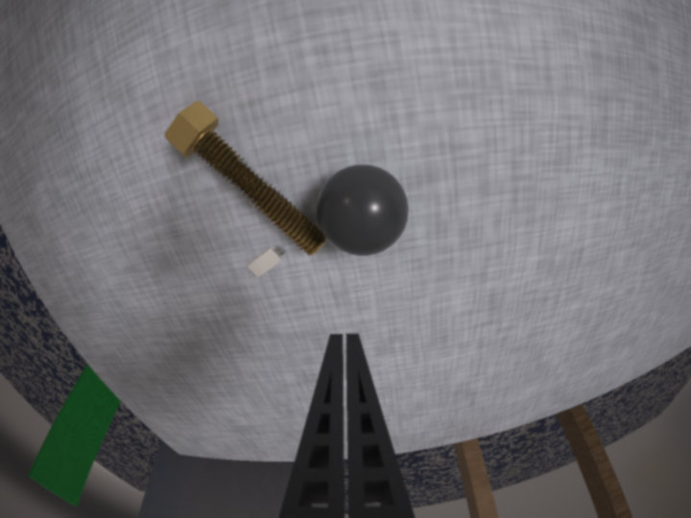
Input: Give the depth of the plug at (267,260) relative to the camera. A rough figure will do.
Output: Approximately 9 in
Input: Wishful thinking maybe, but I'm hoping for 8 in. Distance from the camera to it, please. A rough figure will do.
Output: Approximately 9 in
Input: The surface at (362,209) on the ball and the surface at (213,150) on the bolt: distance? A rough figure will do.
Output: Approximately 4 in
